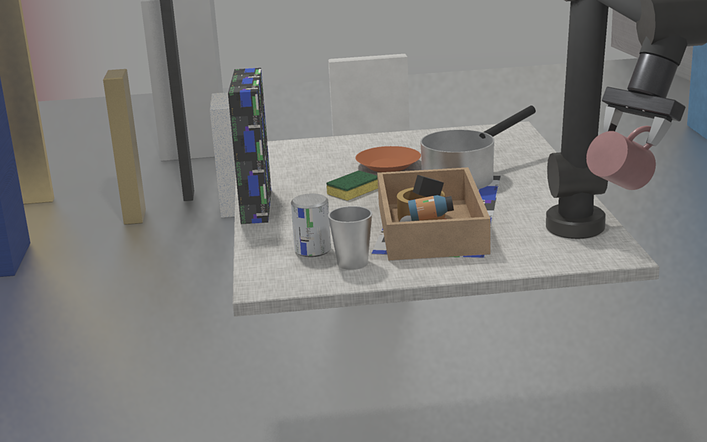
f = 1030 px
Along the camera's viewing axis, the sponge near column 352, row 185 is 7.6 ft out.
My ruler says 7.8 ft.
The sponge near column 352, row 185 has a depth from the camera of 7.8 ft.
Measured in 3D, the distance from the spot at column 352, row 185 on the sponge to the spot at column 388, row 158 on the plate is 0.9 ft.
